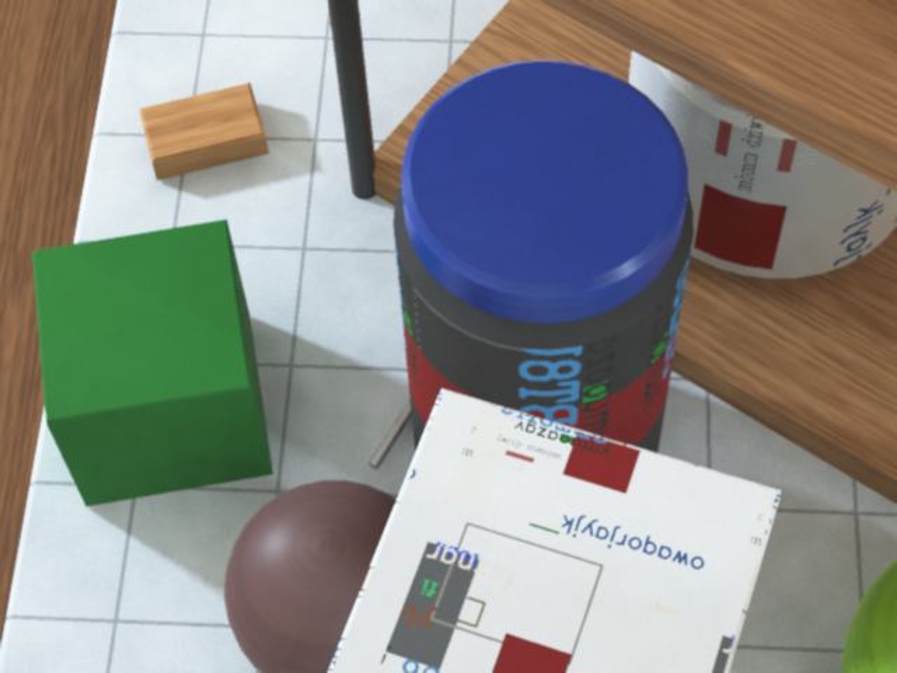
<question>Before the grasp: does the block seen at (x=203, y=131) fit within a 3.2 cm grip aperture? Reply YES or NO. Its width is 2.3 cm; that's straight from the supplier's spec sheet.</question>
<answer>YES</answer>
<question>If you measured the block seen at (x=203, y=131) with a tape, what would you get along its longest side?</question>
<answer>3.6 cm</answer>
